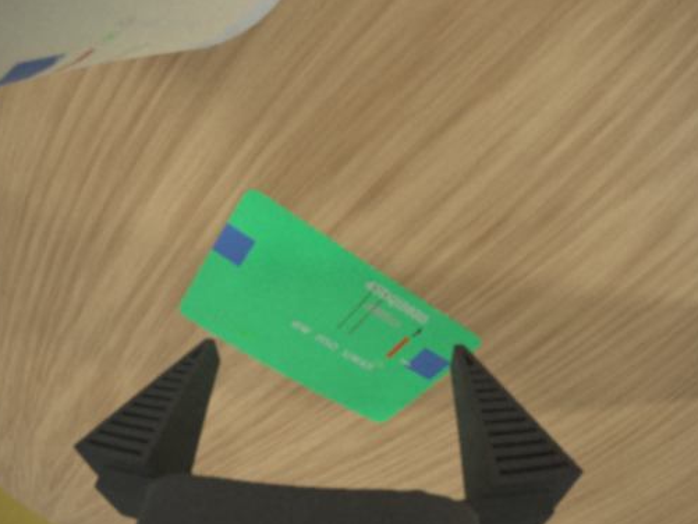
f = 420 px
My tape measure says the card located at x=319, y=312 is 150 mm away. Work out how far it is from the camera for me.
The answer is 150 mm.

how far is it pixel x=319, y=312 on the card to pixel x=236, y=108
I get 77 mm.

